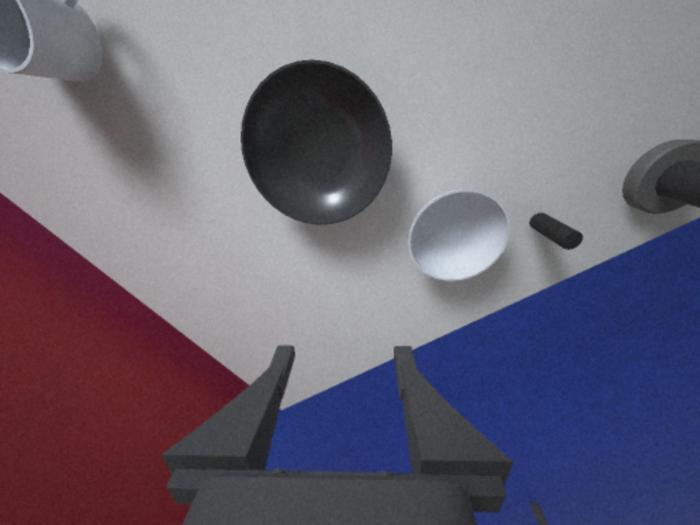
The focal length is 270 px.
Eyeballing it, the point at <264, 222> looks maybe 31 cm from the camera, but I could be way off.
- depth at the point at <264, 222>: 41.3 cm
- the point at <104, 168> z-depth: 38.8 cm
